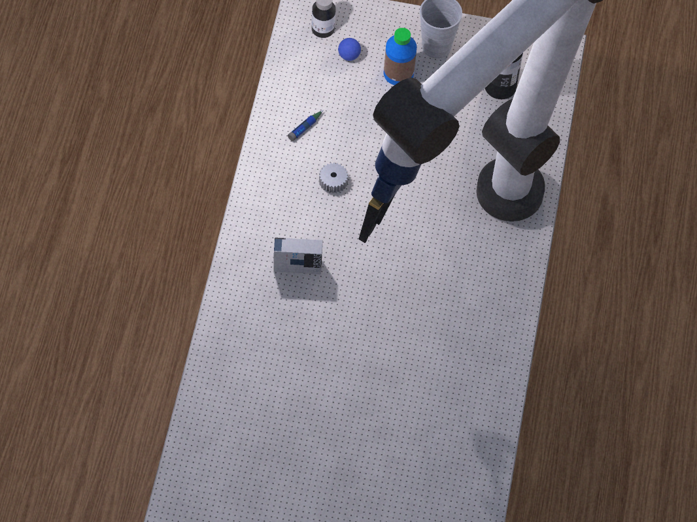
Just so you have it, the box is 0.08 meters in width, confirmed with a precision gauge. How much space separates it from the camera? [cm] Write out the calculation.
True size ~ 8.0 cm (your figure)
Edges: (274, 254), (321, 257)
Size in pixels = sqrt((321 - 274)**2 + (257 - 254)**2) = 47 px
Focal length ~ 2080 px
Depth = focal length * true size / size in pixels = 2080 * 8.0 / 47 = 354.0 cm
